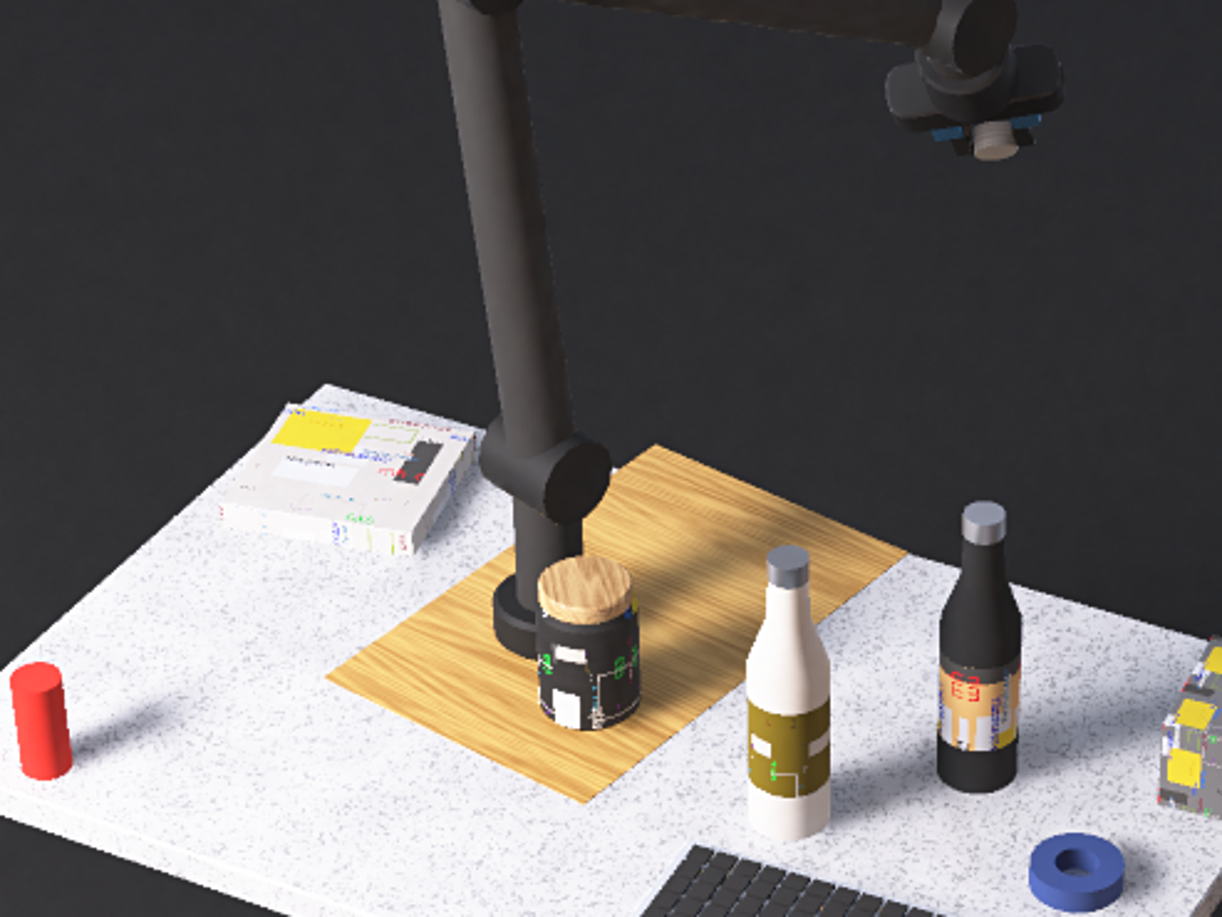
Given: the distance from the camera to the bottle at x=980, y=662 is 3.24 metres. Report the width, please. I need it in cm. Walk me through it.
Distance from the camera = 324.0 cm (as stated)
Endpoints: (939, 646), (1018, 649)
Apparent size = √((1018 - 939)² + (649 - 646)²) = 79 px
Focal length ≈ 4180 px
Actual size = distance from the camera × apparent size / focal length = 324.0 × 79 / 4180 = 6.1 cm
